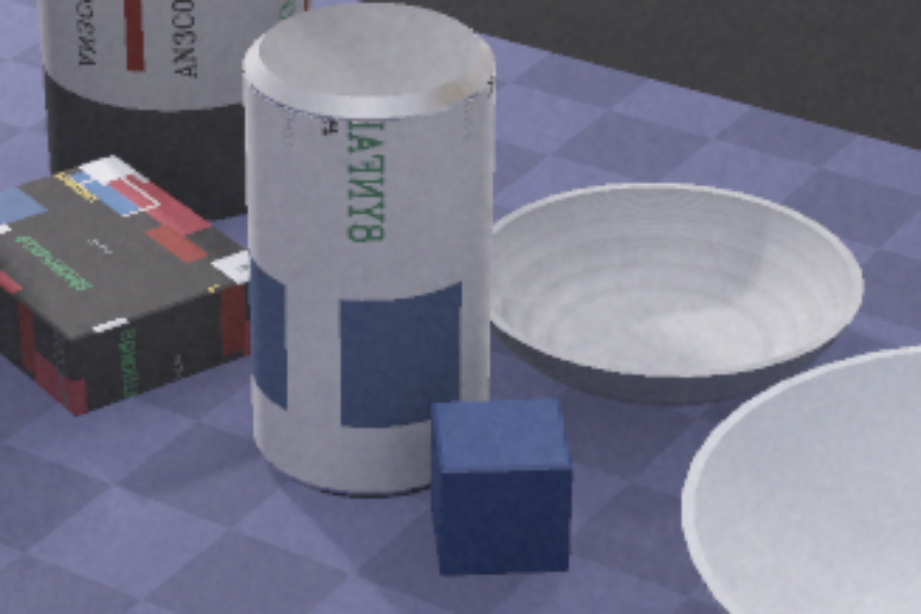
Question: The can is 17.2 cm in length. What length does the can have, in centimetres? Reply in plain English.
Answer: Using the given value, 17.2 cm.

